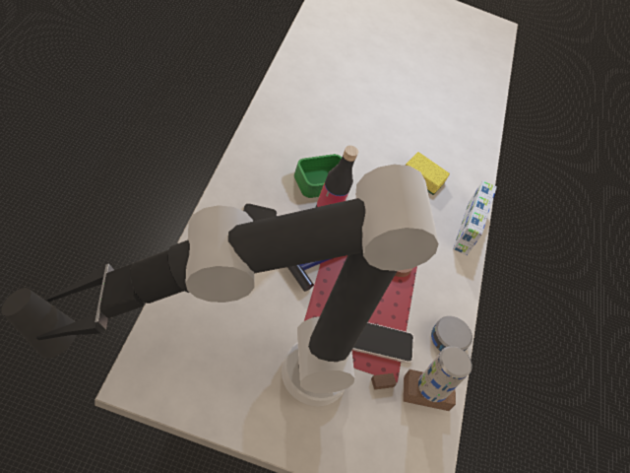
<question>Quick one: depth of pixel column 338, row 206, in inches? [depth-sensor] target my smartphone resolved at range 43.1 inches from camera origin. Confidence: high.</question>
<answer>38.5</answer>
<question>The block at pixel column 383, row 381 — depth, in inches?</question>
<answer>54.9</answer>
